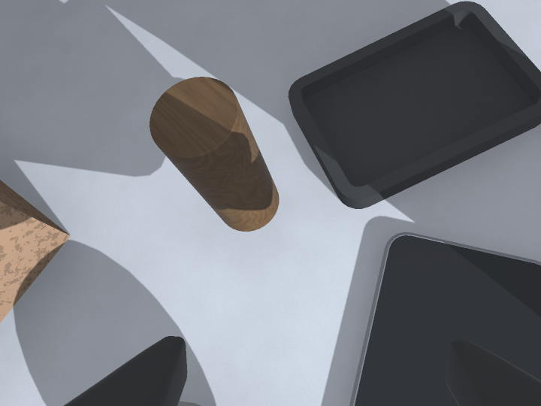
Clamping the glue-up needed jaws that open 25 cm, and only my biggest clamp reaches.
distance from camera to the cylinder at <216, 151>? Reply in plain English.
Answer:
Roughly 15 cm from the viewpoint.
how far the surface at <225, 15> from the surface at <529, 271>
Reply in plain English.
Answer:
roughly 22 cm
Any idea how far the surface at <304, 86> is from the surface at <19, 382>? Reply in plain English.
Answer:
Around 20 cm, point to point.
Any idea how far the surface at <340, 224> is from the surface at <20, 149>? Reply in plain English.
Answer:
My estimate is 20 cm.
